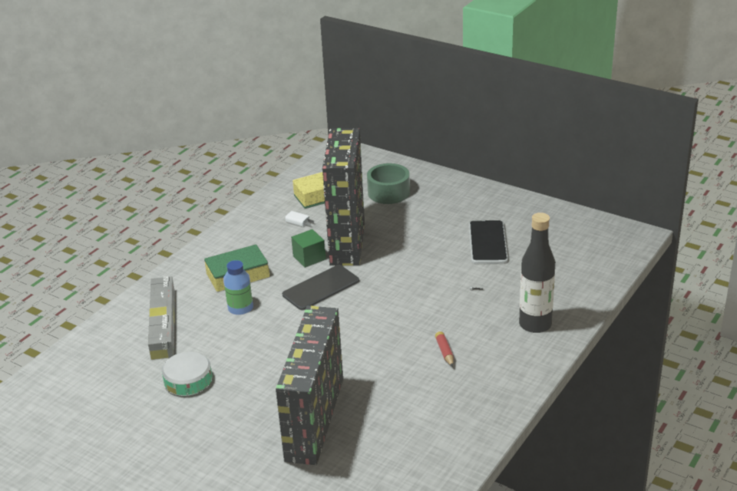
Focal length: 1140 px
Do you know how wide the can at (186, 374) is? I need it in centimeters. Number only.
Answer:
8
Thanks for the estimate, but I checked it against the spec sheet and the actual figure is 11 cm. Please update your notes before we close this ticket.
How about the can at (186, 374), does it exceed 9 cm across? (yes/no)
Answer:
yes
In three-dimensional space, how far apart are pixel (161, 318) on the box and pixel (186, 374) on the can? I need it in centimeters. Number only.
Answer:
22
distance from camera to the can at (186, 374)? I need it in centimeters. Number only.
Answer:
255
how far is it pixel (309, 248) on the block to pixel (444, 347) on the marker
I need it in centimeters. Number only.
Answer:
50
